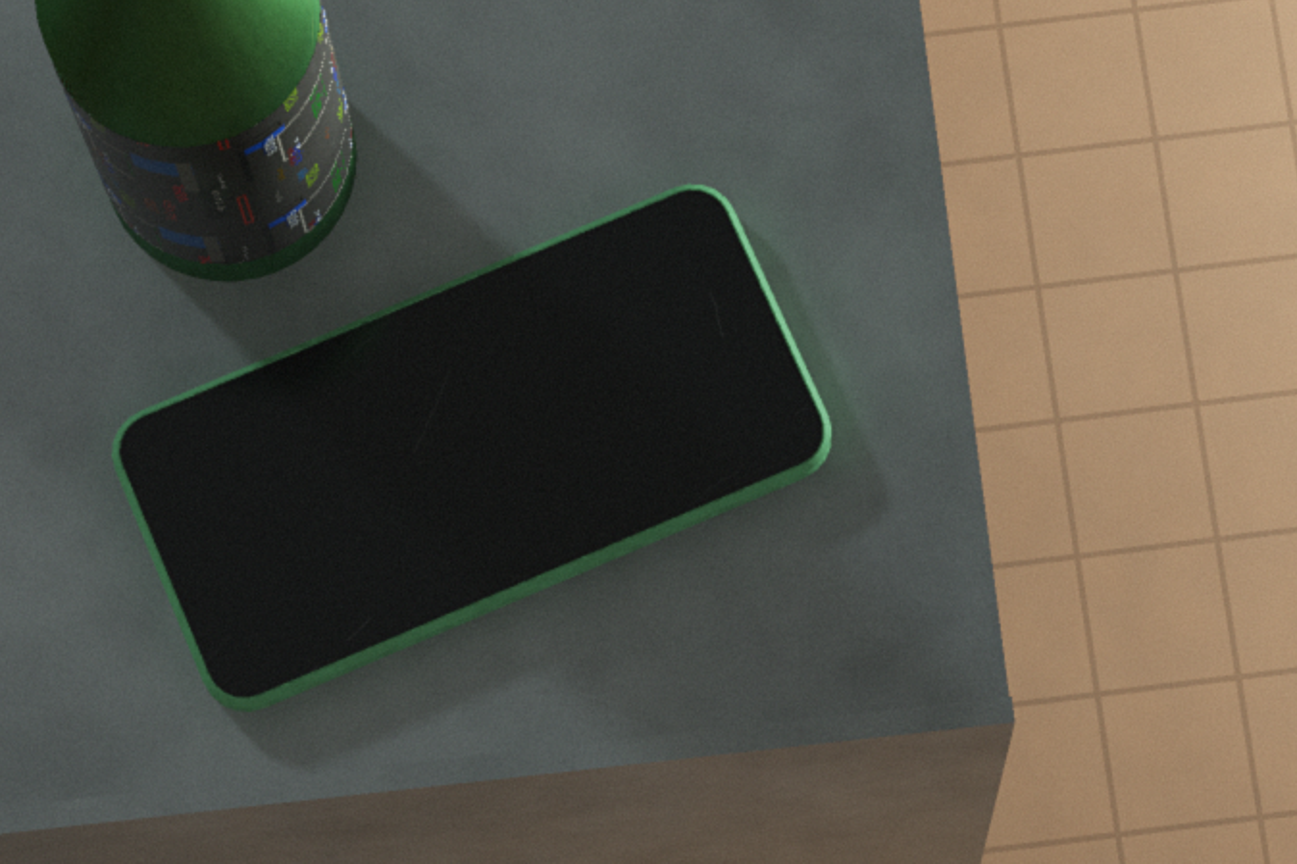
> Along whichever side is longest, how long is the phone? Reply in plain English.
158 mm.
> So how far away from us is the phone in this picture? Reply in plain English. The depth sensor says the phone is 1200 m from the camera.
That 1200 m doesn't fit this picture. I'd estimate 1184 mm.
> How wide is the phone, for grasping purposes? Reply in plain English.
roughly 77 mm
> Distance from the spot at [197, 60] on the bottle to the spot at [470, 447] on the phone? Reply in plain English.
Somewhere around 149 mm.
